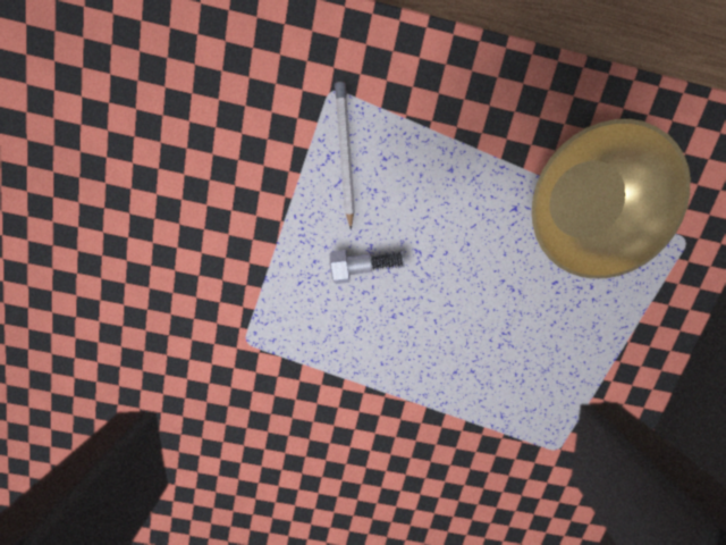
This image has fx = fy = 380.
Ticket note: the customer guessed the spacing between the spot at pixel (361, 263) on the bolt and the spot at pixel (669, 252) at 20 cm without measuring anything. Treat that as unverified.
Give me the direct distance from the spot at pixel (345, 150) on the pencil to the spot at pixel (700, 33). about 100.9 cm
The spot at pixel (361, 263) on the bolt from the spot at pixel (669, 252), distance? about 27.2 cm
